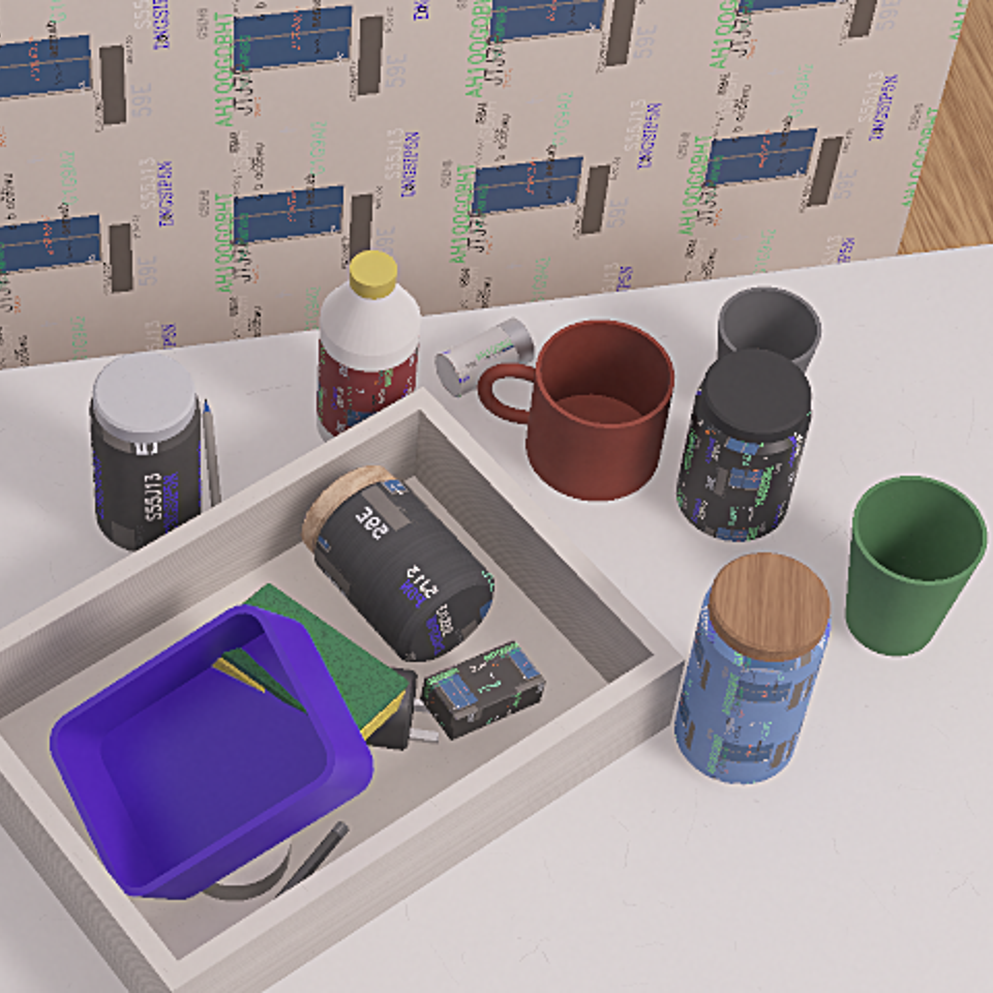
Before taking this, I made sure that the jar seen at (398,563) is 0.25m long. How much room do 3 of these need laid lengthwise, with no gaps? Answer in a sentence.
It works out to 0.75m.
